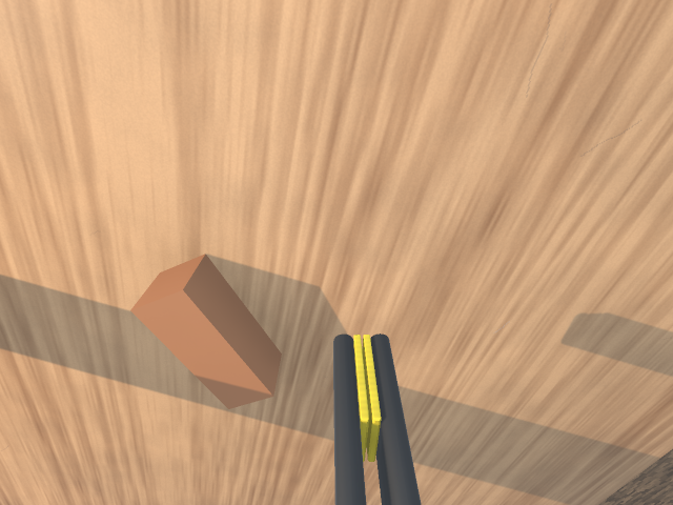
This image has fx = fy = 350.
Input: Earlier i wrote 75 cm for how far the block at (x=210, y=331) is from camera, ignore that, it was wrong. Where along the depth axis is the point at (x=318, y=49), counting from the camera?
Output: 11.5 cm, roughly.
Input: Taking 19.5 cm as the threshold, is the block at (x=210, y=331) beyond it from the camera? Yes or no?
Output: no
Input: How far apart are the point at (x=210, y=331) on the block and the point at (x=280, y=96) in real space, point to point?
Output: Somewhere around 9.8 cm.
